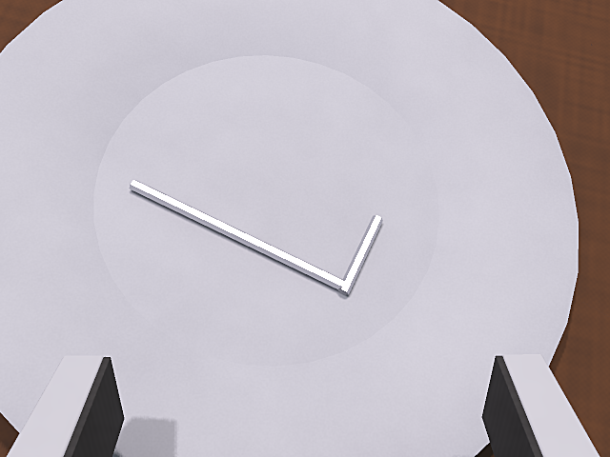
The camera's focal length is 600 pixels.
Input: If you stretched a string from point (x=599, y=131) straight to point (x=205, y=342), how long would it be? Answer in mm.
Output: 181mm.
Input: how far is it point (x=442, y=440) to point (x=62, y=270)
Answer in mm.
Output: 130mm.
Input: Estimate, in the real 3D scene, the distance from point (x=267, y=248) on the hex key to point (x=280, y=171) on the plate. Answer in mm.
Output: 32mm.
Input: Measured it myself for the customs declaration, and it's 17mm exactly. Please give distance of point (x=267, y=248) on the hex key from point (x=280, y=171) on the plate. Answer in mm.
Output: 17mm.
